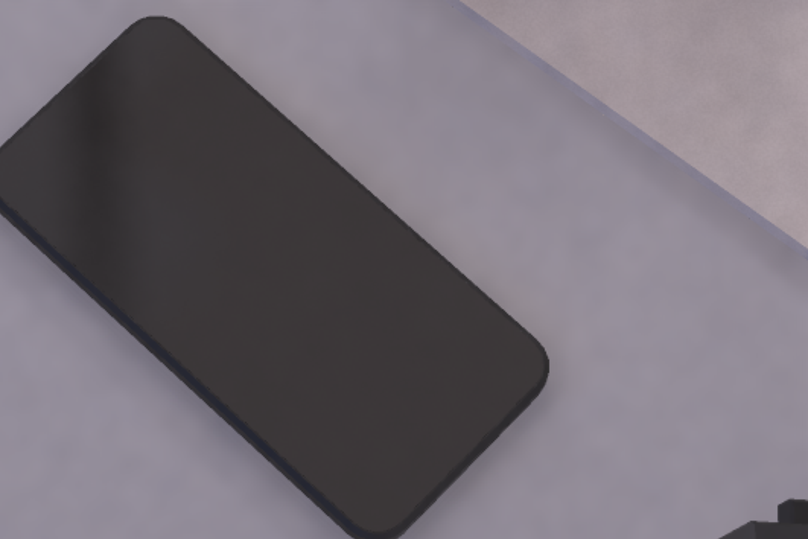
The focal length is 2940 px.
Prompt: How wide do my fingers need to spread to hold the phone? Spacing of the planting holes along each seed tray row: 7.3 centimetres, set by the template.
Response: 7.5 centimetres

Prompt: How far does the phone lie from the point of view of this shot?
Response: 80.4 centimetres

